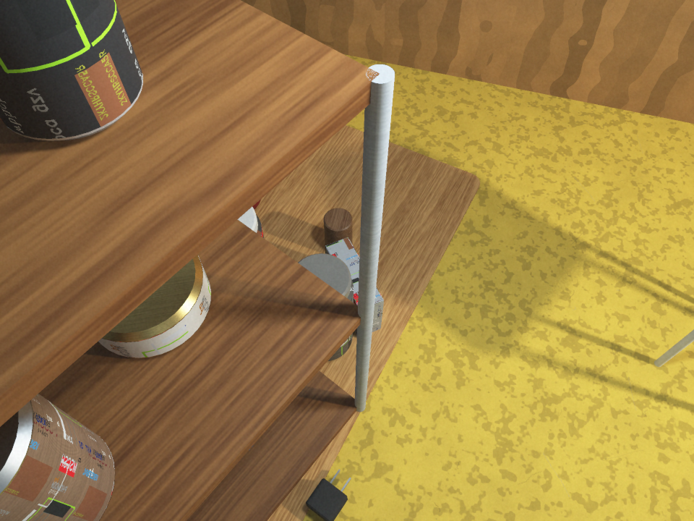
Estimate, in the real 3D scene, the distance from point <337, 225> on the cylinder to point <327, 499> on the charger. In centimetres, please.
28.7

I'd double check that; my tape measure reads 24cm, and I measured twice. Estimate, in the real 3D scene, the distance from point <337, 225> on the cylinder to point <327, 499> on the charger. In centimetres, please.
24

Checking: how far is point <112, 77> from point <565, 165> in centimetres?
57.5

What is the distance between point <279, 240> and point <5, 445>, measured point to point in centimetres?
39.2

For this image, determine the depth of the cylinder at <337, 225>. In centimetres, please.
52.5

